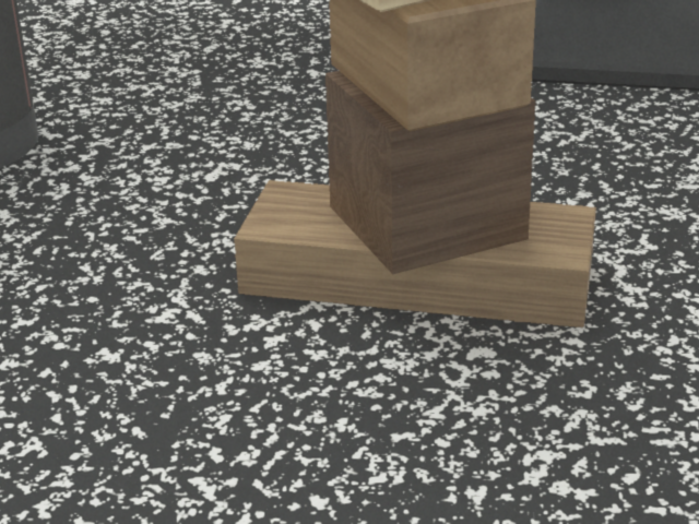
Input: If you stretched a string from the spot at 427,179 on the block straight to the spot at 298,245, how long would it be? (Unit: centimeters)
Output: 5.3 centimeters
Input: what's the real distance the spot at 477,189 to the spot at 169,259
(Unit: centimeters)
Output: 11.8 centimeters
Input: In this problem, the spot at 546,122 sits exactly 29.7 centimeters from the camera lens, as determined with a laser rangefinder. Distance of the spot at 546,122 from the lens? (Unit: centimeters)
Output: 29.7 centimeters
